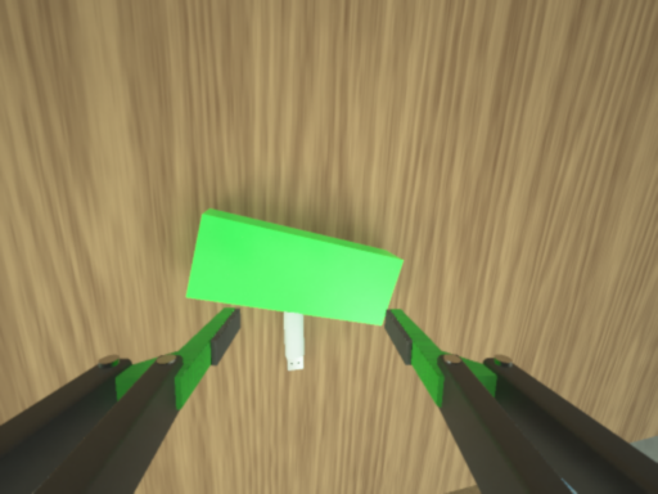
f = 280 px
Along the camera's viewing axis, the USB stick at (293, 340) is 0.208 m out.
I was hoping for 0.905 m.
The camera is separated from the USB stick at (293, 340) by 0.208 m.
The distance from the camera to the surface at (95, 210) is 0.166 m.
